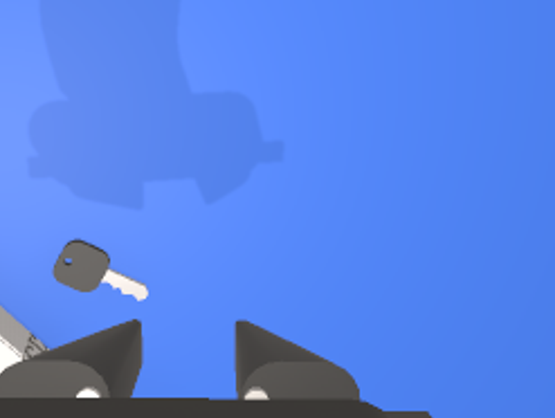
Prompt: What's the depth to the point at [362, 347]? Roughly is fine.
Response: The point at [362, 347] sits about 12 inches away.

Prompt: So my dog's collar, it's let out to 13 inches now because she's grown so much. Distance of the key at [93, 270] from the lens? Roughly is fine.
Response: I'd say 9 inches.

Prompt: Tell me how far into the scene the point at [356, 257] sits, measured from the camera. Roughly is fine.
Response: Its depth is about 11 inches.

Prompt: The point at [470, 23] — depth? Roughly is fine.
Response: It's 10 inches away.

